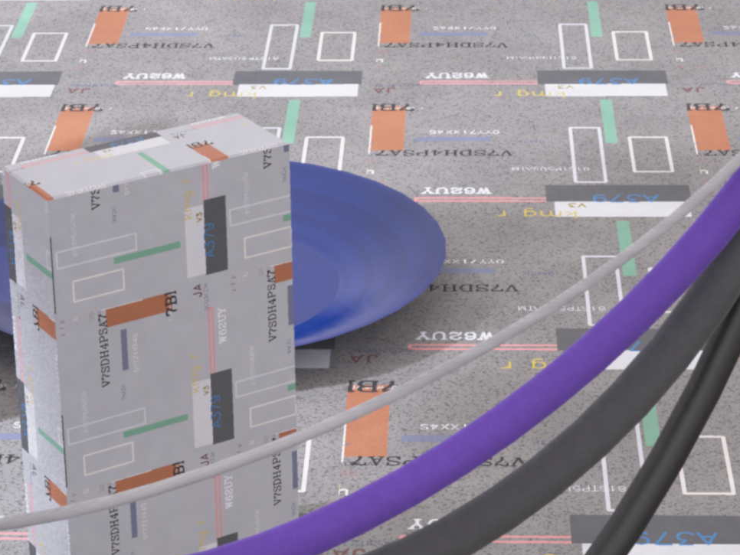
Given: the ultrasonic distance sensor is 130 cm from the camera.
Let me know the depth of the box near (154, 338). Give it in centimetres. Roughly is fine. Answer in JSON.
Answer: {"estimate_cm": 98}
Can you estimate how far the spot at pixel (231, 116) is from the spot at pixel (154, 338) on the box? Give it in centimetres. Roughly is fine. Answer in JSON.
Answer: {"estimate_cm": 9}
